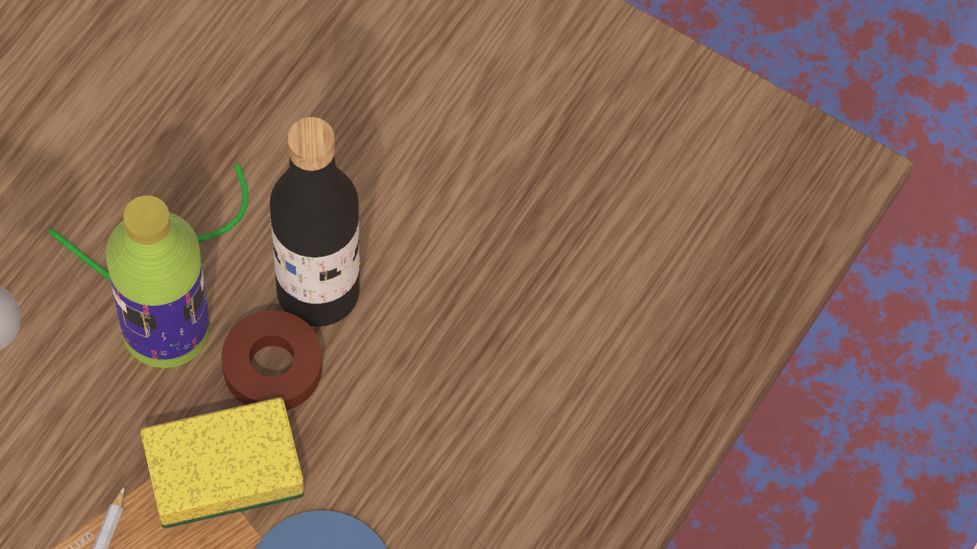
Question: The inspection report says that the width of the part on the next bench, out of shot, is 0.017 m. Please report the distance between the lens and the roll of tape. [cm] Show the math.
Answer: Real size ≈ 7.1 cm
Edges: (222, 352), (321, 365)
Apparent size = √((321 − 222)² + (365 − 352)²) = 100 px
Focal length ≈ 2700 px
Distance from the camera = focal length × real size ÷ apparent size = 2700 × 7.1 ÷ 100 = 191.7 cm
